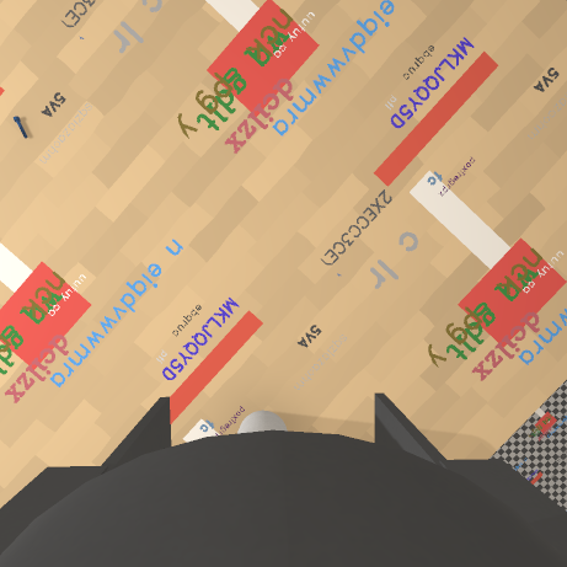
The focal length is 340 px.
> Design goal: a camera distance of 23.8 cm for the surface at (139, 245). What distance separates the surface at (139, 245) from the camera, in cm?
~30.7 cm.
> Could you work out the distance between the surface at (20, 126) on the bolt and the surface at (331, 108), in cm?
~28 cm.
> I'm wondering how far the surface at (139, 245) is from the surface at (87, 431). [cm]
~18.5 cm.
